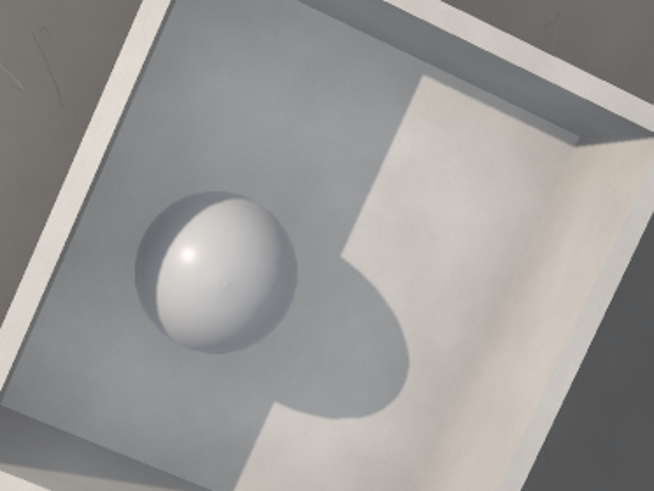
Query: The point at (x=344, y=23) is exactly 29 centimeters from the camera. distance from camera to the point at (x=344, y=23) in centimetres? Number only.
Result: 29
